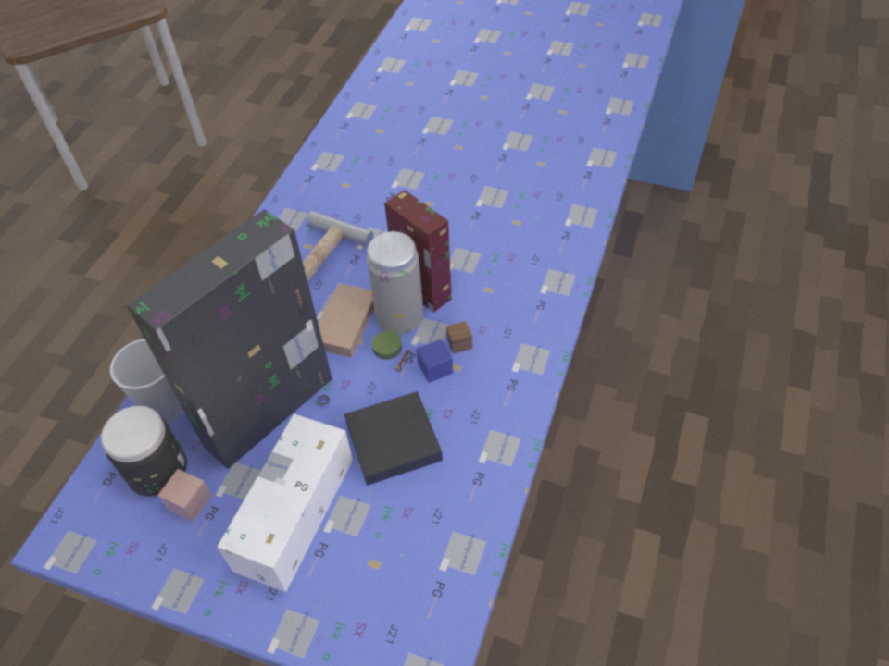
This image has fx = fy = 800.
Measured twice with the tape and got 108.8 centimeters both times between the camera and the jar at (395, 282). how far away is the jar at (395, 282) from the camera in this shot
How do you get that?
Distance from the camera ≈ 108.8 cm, as given
There's nothing to calculate: the depth is 108.8 cm.
